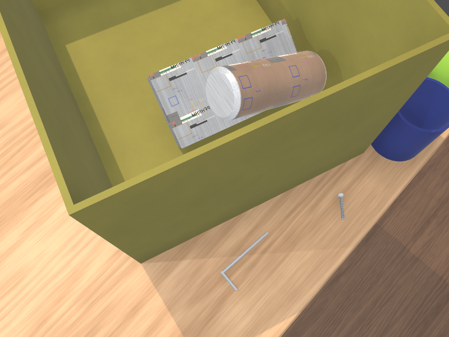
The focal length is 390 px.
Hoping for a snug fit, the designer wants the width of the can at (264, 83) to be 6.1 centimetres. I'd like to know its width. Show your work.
Depth ≈ 40.0 cm
Endpoints: (261, 59), (271, 108)
Size in pixels = √((271 − 261)² + (108 − 59)²) = 50 px
Real size = depth × size in pixels ÷ focal length = 40.0 × 50 ÷ 390 = 5.1 cm
